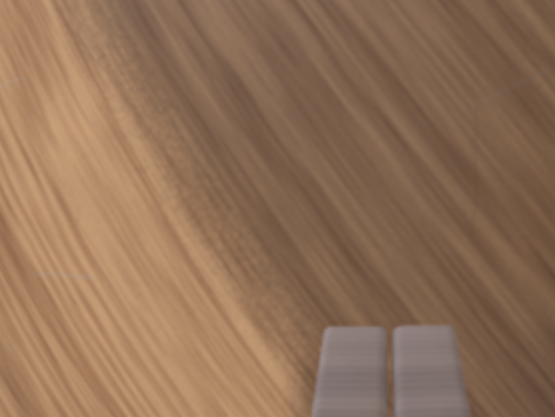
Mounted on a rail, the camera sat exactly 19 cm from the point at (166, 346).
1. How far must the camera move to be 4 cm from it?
15 cm
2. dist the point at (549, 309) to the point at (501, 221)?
2.3 cm
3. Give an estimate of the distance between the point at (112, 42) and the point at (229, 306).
8.3 cm
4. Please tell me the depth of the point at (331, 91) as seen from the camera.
14.9 cm
